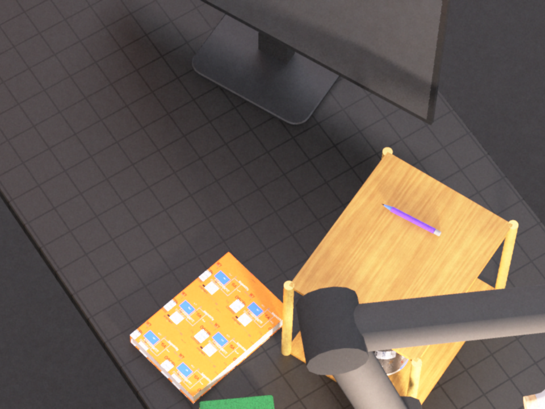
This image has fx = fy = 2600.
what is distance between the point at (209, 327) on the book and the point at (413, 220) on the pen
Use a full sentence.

Measured point to point, the point at (209, 327) on the book and the point at (413, 220) on the pen are 38cm apart.

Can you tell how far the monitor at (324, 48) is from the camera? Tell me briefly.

The camera is separated from the monitor at (324, 48) by 410cm.

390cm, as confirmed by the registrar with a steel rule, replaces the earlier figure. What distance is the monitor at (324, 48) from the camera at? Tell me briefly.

The depth of the monitor at (324, 48) is 390cm.

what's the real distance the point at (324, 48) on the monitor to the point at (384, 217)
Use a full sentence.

The Euclidean distance from the point at (324, 48) on the monitor to the point at (384, 217) measures 35cm.

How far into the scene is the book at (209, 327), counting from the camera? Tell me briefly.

The camera is separated from the book at (209, 327) by 380cm.

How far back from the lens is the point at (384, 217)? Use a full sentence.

In camera coordinates, the point at (384, 217) has a depth of 367cm.

